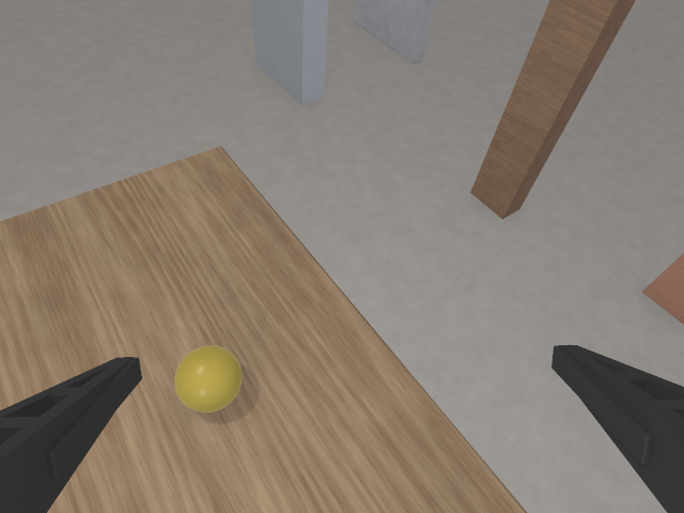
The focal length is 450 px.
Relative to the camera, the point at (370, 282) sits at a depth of 1.413 m.
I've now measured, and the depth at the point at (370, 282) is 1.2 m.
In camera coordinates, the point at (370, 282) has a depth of 1.2 m.
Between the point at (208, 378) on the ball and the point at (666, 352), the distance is 1.297 m.
